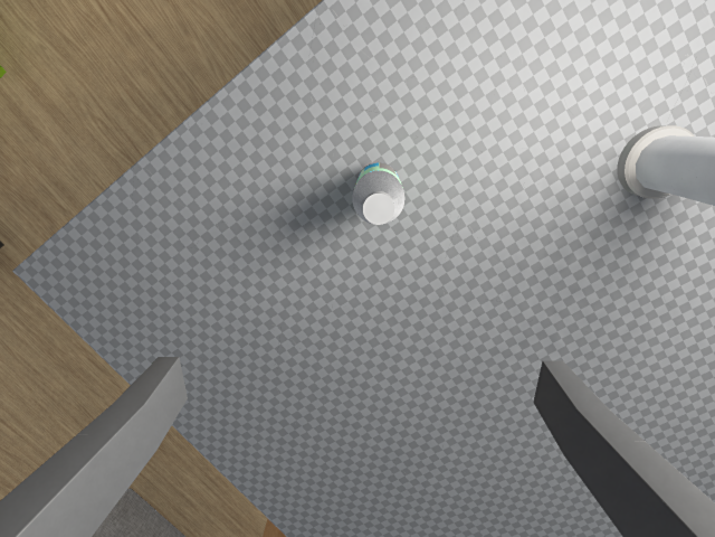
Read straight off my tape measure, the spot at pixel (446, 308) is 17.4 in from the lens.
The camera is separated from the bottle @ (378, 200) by 10.7 in.
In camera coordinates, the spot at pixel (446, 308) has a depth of 17.4 in.
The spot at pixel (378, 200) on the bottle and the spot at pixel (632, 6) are 11.5 in apart.
